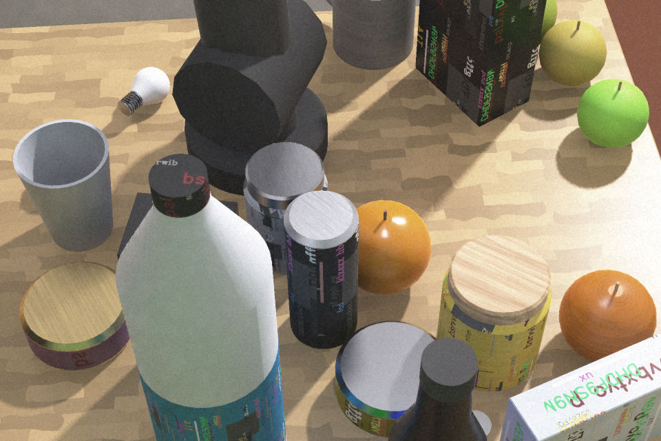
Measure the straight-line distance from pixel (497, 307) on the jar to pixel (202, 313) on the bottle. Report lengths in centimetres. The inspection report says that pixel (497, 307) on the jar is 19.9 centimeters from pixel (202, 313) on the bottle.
19.9
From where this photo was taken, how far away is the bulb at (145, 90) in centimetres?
80.3
